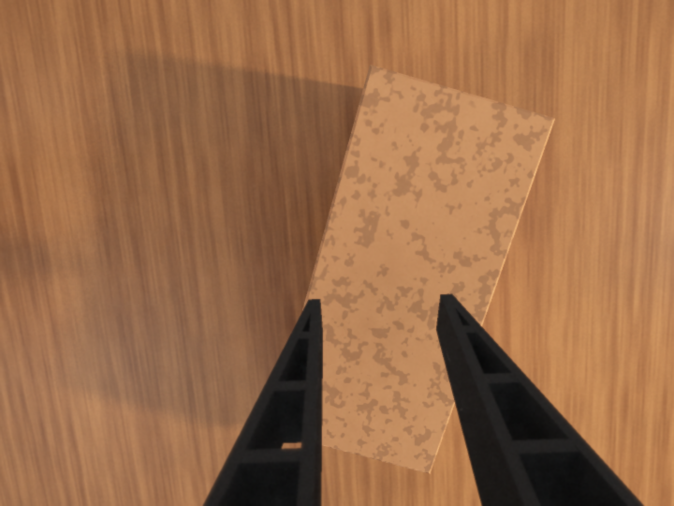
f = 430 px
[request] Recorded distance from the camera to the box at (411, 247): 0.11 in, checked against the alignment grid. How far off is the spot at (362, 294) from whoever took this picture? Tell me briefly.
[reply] 5.3 in or so.
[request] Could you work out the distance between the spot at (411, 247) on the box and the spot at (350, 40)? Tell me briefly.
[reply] Roughly 3.1 in.
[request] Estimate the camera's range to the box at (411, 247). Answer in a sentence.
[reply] Roughly 5.2 in. The 0.11 in figure must have the wrong number or unit.
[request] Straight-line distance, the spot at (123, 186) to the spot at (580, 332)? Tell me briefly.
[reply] Looks like 7.3 in.
